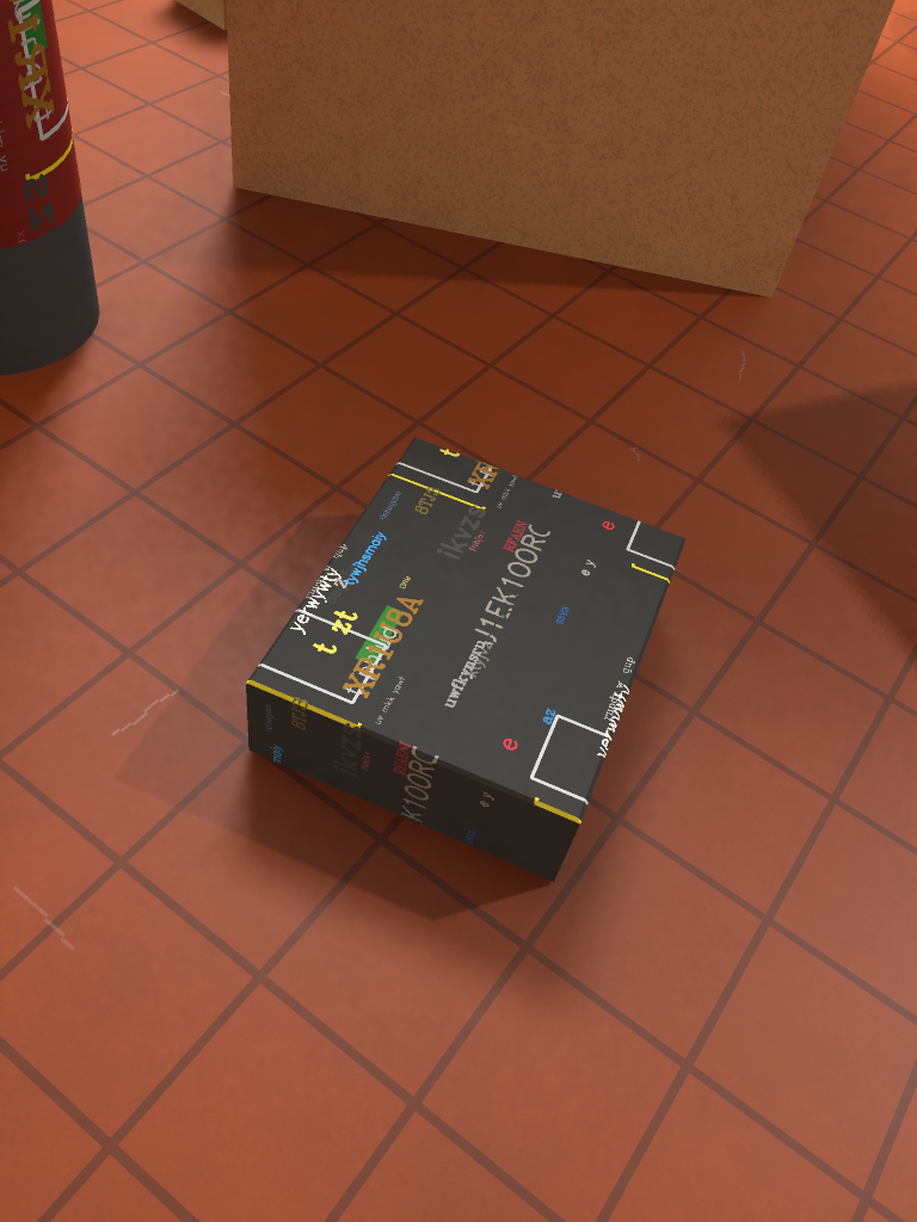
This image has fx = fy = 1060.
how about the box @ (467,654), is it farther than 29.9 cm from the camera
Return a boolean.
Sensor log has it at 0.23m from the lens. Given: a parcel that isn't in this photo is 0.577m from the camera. False
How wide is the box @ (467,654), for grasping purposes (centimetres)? 7.3 cm
